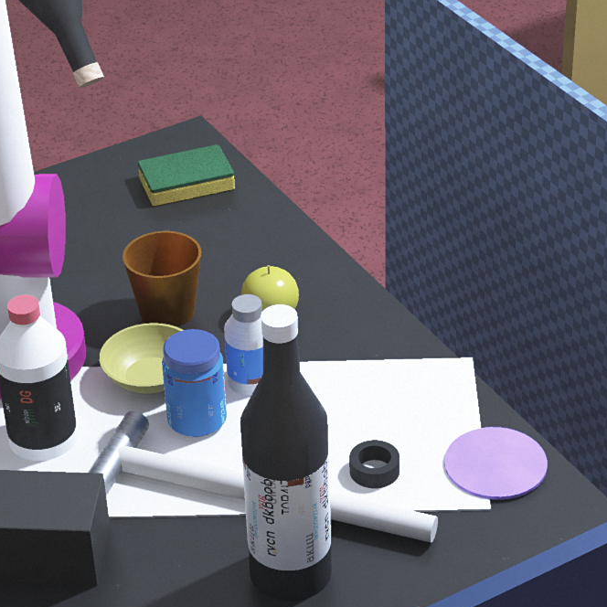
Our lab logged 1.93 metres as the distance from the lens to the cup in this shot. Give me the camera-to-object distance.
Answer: 1.93 metres.
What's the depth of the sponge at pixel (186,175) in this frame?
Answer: 2.17 metres.
